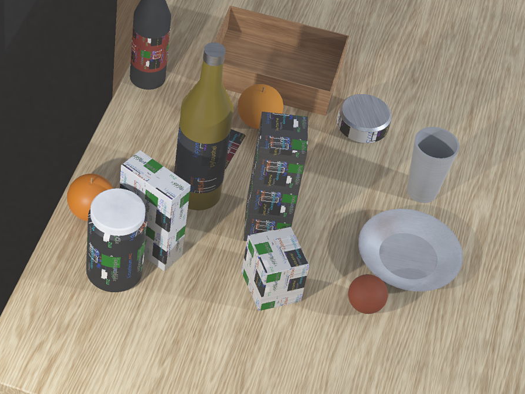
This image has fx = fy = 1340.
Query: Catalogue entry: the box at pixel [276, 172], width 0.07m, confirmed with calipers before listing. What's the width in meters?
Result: 0.07m wide.
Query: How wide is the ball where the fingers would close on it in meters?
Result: 0.05m
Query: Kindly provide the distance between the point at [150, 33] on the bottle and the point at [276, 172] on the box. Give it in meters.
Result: Straight line: 0.36m.
